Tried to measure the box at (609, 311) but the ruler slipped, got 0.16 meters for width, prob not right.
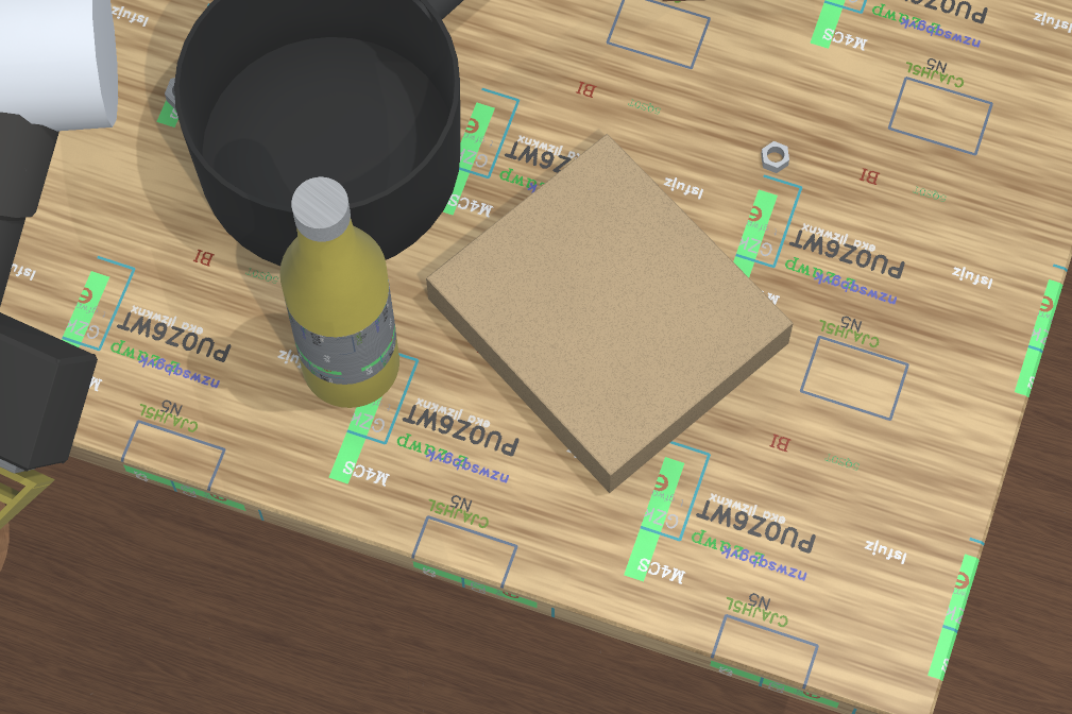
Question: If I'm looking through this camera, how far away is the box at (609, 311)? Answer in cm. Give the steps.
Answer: True span ≈ 17.1 cm
Endpoints: (514, 208), (705, 412)
Apparent span = √((705 - 514)² + (412 - 208)²) = 279 px
Focal length ≈ 2680 px
Distance from the camera = focal length × true span / apparent span = 2680 × 17.1 / 279 = 164.3 cm
